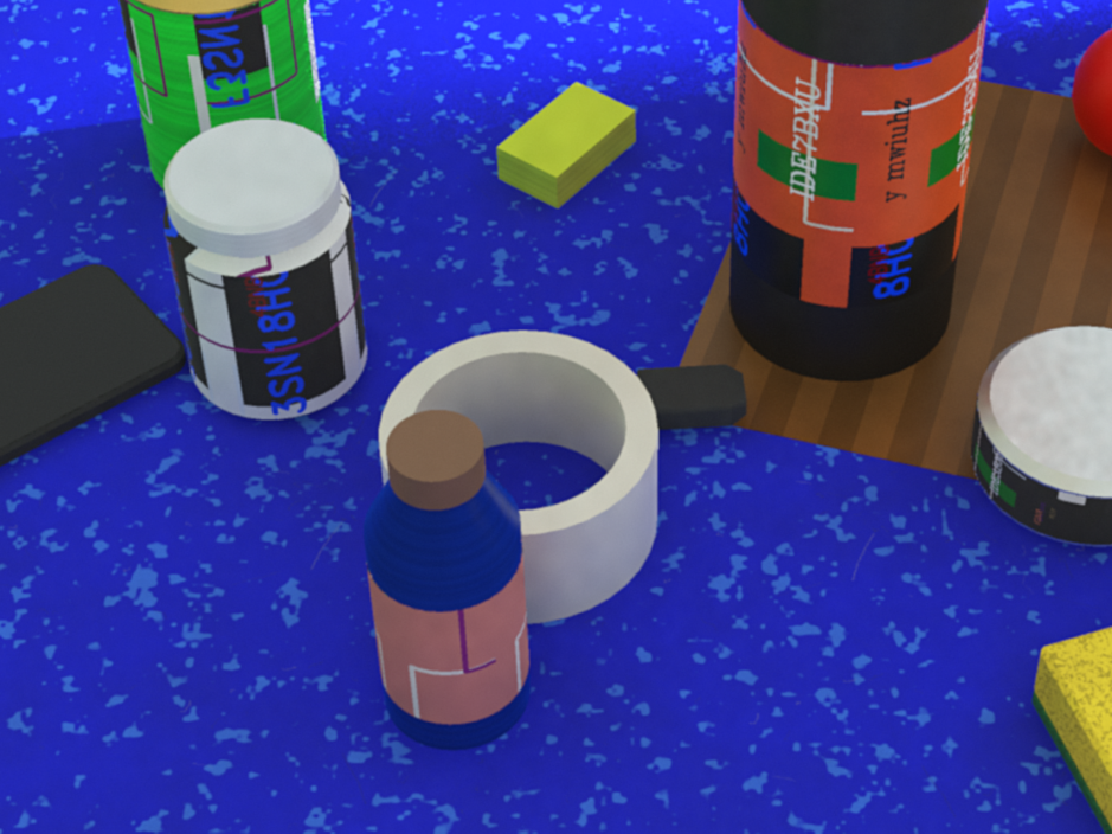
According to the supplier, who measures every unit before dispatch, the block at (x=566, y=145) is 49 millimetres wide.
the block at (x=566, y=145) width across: 49 millimetres.
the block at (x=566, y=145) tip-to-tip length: 77 millimetres.
